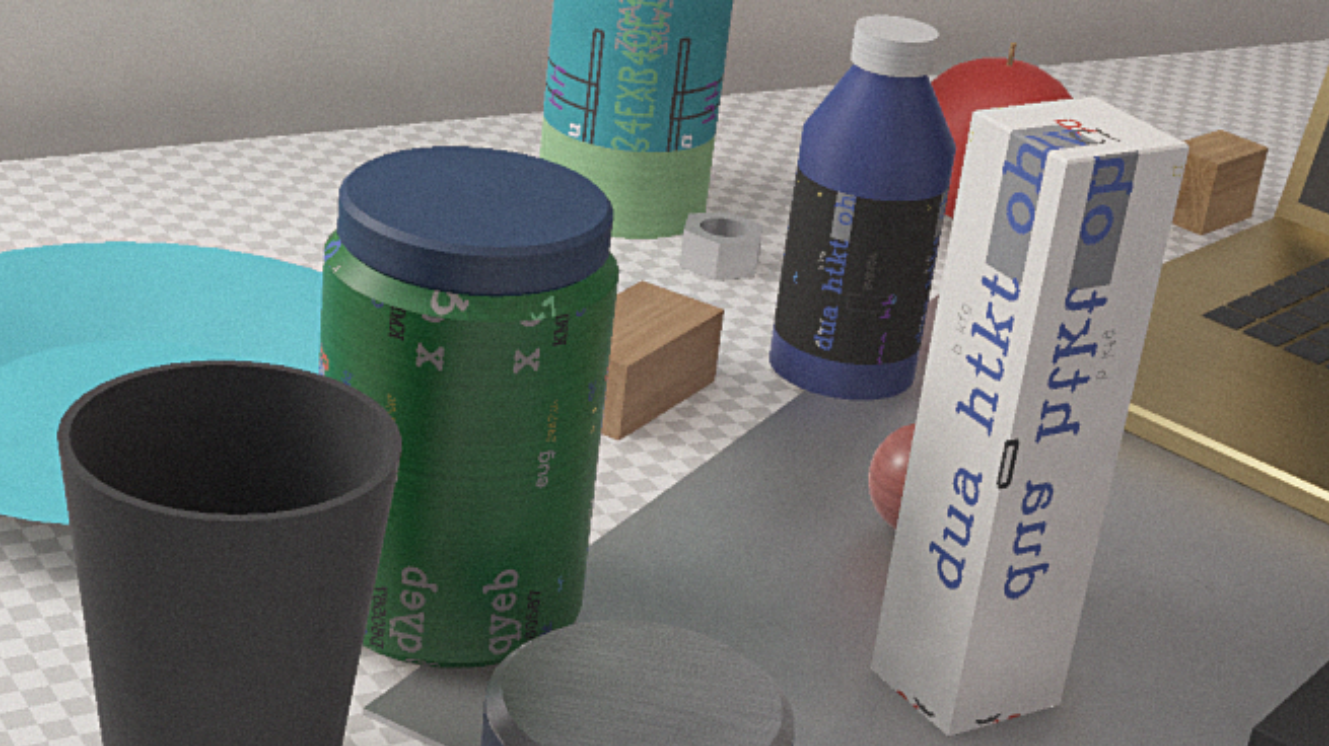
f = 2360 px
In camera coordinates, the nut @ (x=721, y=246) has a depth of 97.9 cm.
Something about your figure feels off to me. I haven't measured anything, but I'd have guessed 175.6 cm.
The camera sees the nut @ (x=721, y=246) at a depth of 97.9 cm.
